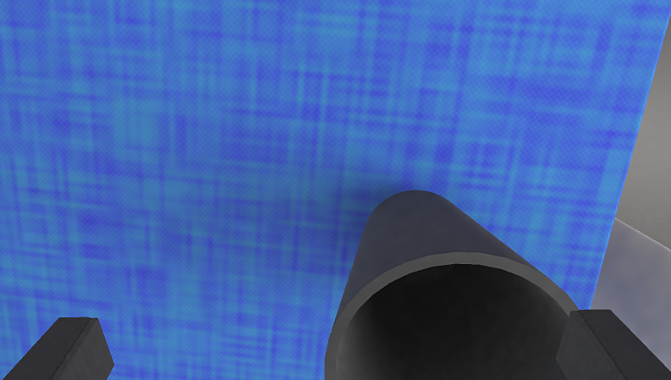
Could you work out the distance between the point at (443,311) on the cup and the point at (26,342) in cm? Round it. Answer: I get 22 cm.
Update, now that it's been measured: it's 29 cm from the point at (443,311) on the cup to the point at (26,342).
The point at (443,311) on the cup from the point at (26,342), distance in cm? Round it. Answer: I get 29 cm.
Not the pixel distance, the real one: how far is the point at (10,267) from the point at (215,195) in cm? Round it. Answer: I get 15 cm.
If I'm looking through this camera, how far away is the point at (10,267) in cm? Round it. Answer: 30 cm.
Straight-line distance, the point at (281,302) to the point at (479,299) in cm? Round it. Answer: 13 cm
